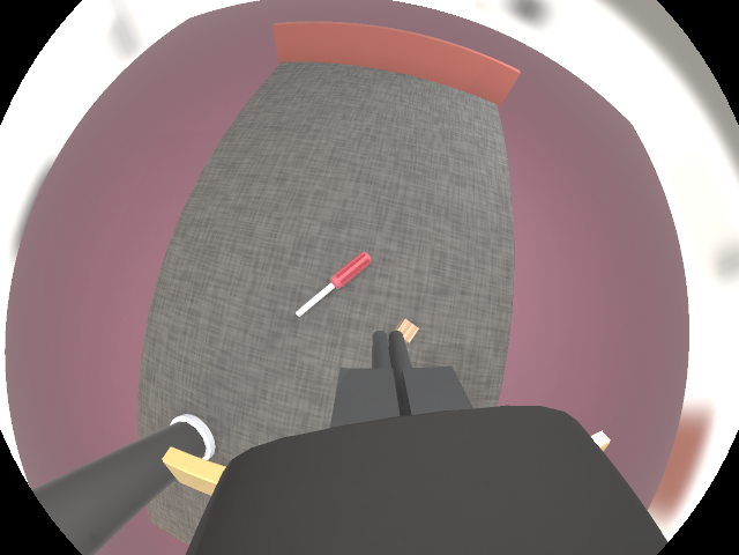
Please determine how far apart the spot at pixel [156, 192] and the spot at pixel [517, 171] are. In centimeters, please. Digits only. 218.3
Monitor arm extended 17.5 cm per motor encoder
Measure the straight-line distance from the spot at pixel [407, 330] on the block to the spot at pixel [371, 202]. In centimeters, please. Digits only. 21.9
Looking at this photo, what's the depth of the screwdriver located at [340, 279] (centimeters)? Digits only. 35.6
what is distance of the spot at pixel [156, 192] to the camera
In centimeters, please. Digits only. 101.8
